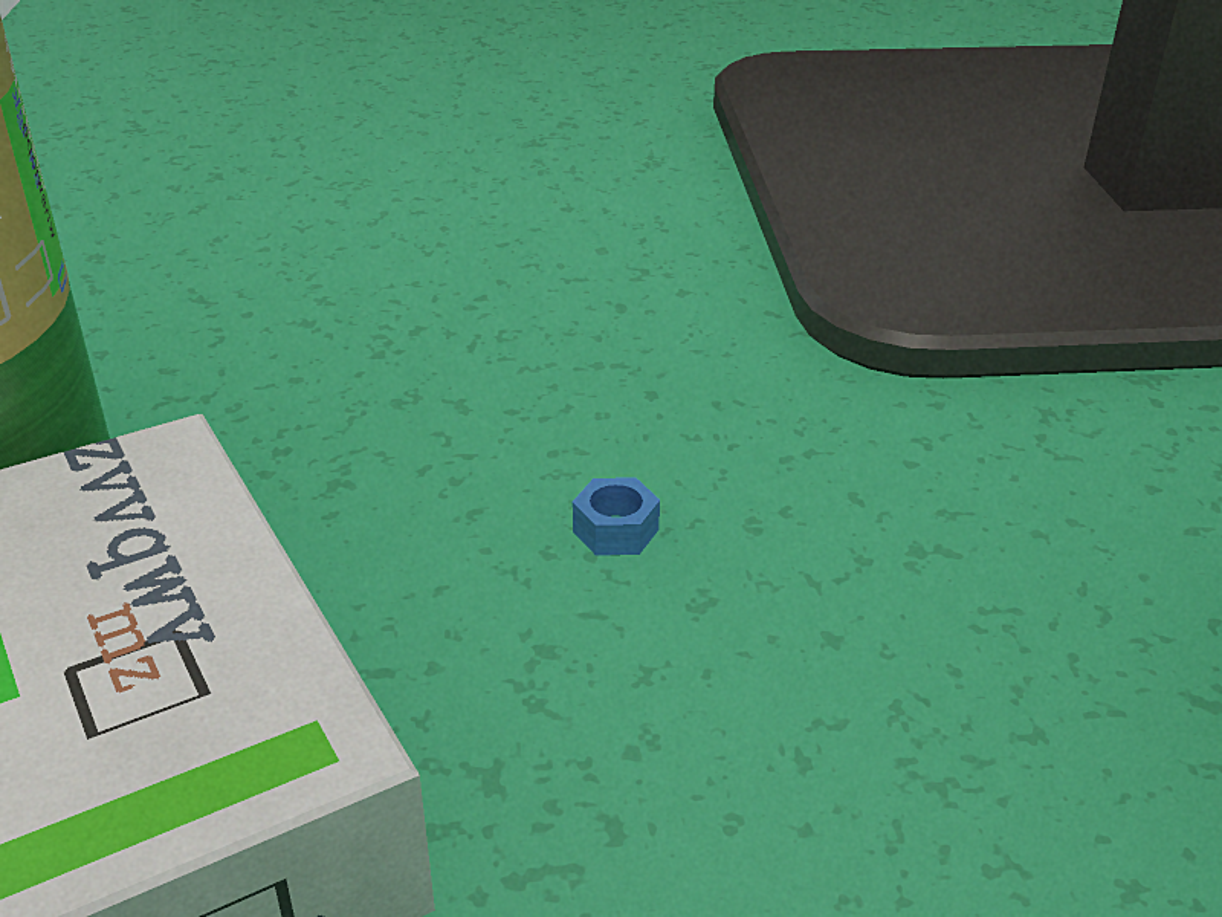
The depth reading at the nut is 23 centimetres.
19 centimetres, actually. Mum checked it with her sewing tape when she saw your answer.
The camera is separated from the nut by 19 centimetres.
